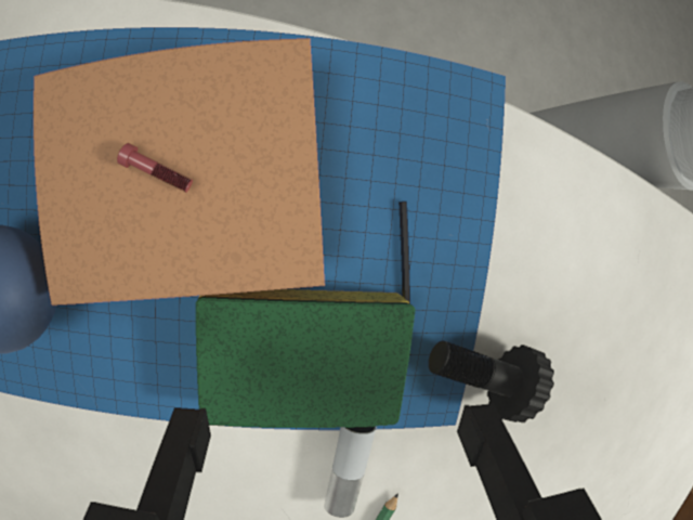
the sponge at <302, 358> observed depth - 0.198 m
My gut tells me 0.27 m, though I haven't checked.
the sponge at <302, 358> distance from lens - 0.198 m
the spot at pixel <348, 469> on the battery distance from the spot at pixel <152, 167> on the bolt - 0.197 m
